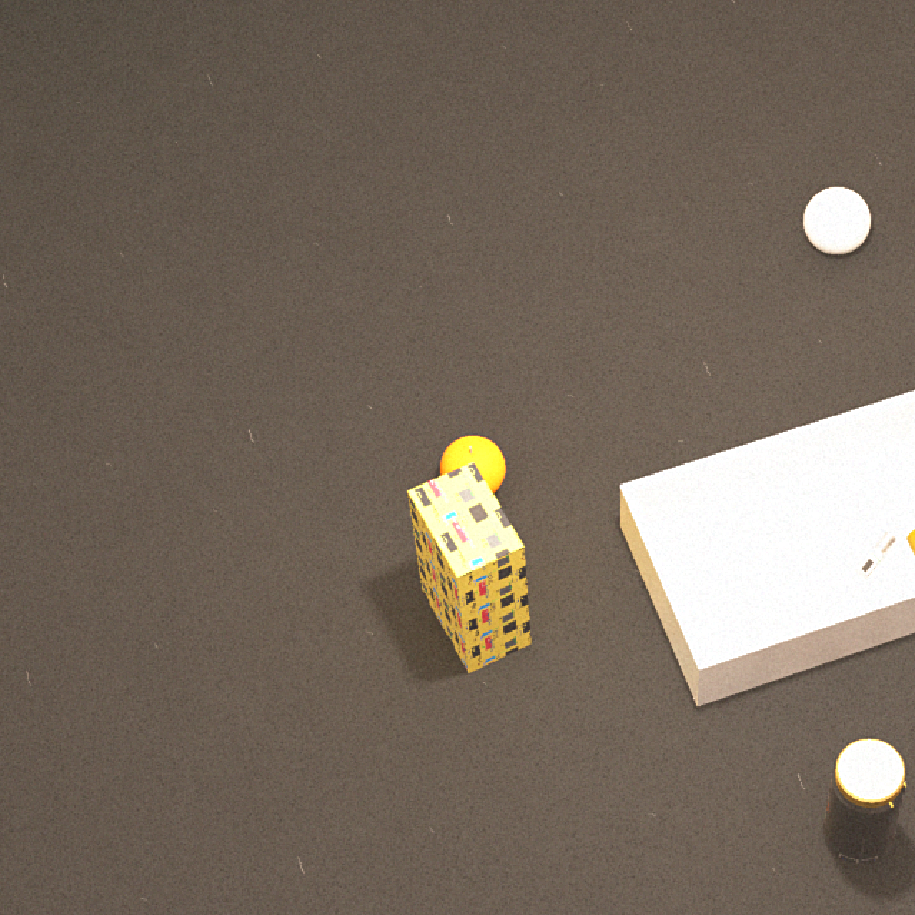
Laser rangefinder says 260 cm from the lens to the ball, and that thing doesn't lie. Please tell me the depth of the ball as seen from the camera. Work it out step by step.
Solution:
Distance from the camera = 260.0 cm, as given
So the depth is 260.0 cm.
